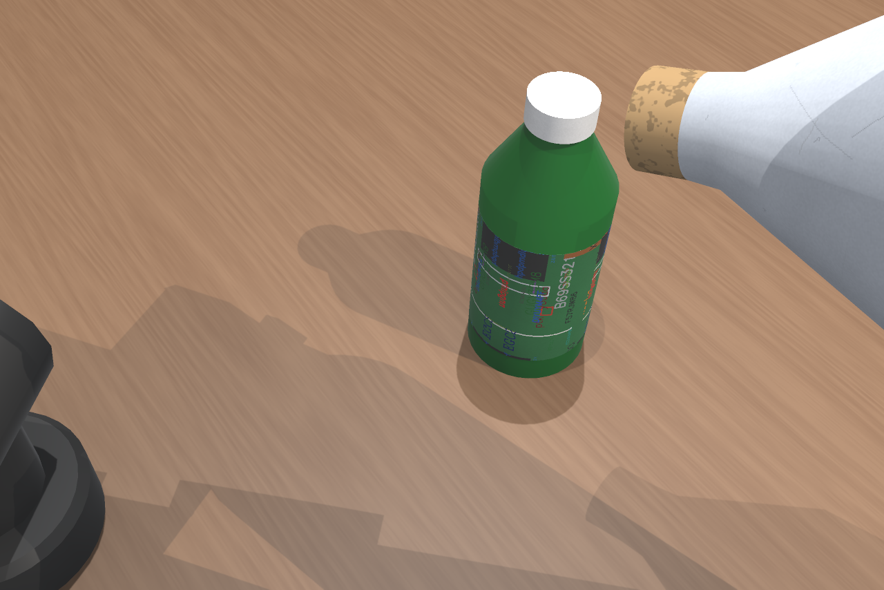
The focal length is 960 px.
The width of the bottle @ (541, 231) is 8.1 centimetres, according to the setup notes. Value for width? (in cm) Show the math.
Physical size ~ 8.1 cm (as stated)
So the width is 8.1 cm.
